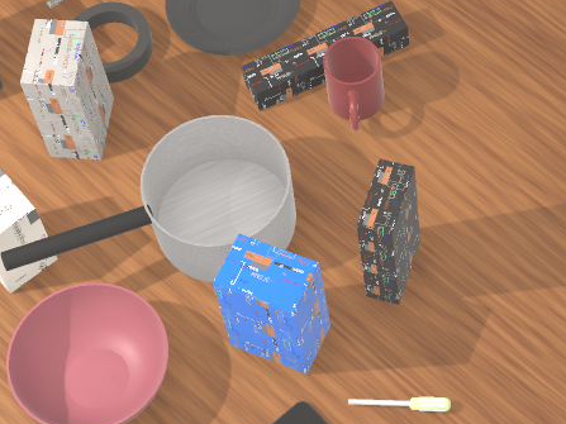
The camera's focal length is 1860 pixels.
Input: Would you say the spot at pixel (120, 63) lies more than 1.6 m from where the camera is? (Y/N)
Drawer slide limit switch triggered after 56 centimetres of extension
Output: Y
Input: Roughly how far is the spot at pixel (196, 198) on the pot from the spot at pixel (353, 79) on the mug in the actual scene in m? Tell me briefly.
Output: Estimated: 0.24 m.
